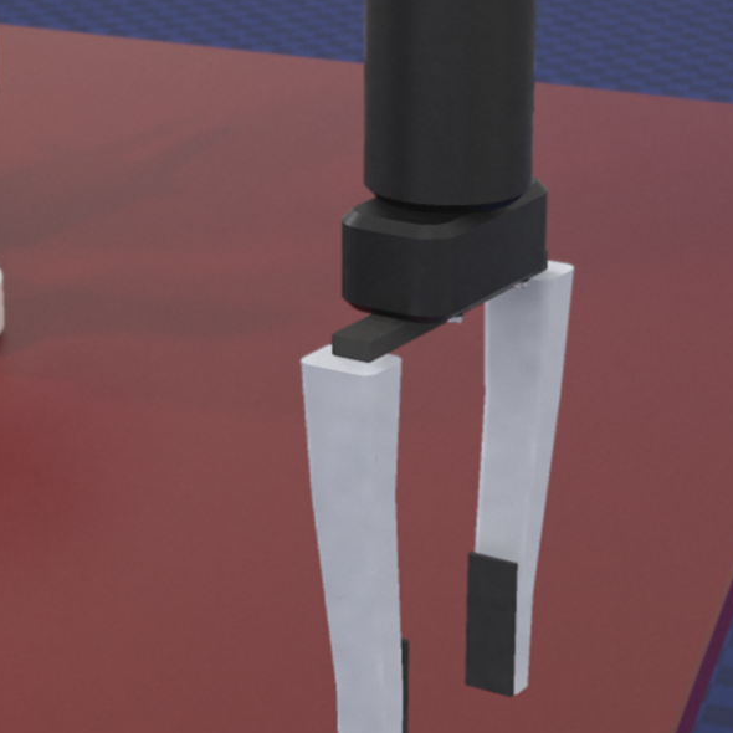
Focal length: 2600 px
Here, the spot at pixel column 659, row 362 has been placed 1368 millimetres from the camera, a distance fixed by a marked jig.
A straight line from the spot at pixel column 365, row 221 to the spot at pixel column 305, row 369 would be 40 millimetres long.
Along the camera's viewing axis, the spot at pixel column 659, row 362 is 1368 millimetres out.
